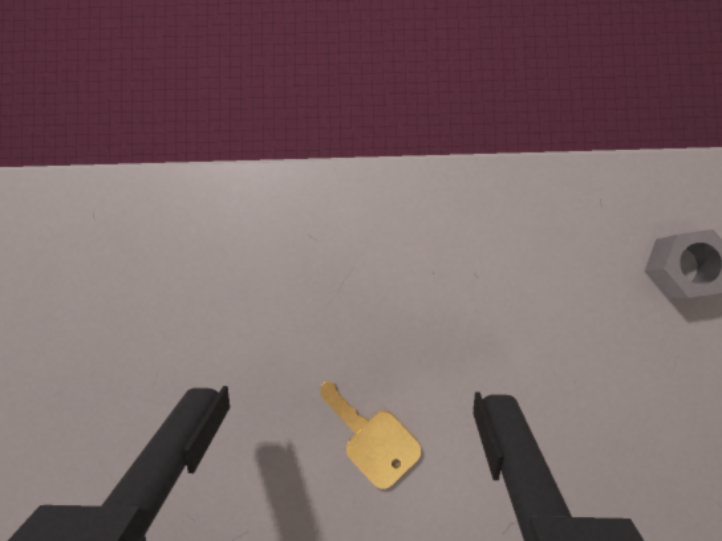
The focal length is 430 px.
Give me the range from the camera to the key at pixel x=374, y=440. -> 17.9 cm, roughly.
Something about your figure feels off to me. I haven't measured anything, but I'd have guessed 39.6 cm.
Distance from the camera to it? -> Approximately 17.9 cm.
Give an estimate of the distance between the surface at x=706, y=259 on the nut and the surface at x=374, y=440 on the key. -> It's about 15.8 cm.
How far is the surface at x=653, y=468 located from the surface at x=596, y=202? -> They're about 11.5 cm apart.
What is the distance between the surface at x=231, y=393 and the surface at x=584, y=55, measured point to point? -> Just about 95.1 cm.
